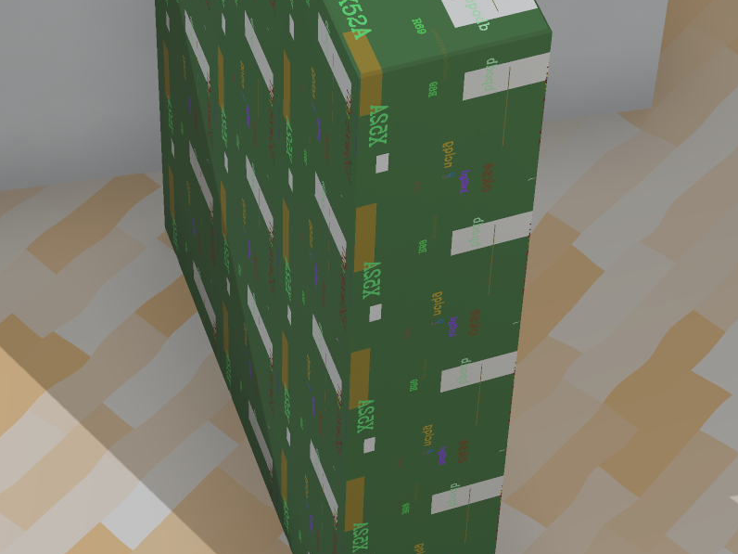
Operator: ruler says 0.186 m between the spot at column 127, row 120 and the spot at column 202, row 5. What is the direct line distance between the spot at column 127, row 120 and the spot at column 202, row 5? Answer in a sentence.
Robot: The vector from the spot at column 127, row 120 to the spot at column 202, row 5 has a length of 0.186 m.
